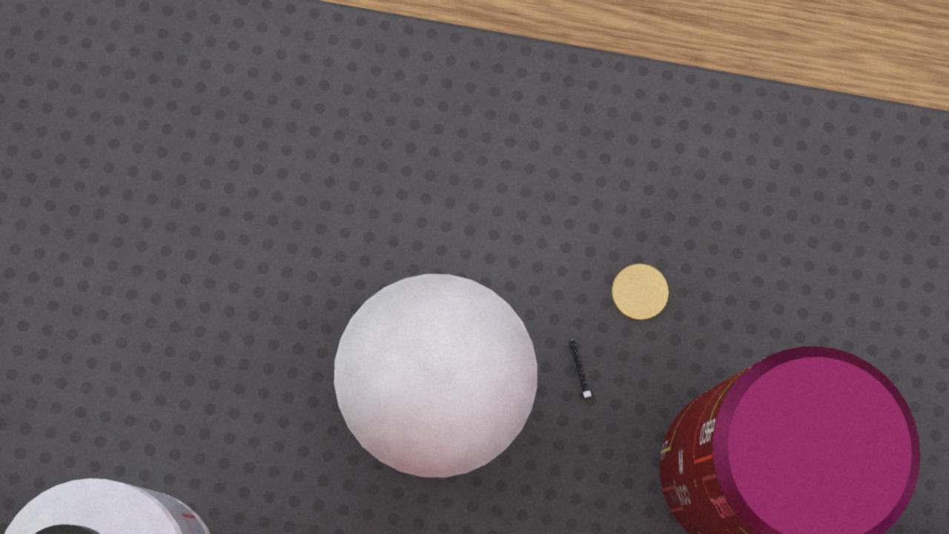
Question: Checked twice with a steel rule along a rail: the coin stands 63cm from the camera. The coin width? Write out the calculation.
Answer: Distance ≈ 63.0 cm, as given
Opposite edges: (612, 291), (668, 291)
Size in pixels = 668 - 612 = 56 px
Focal length ≈ 1610 px
Physical size = distance · size in pixels / focal length = 63.0 · 56 / 1610 = 2.2 cm
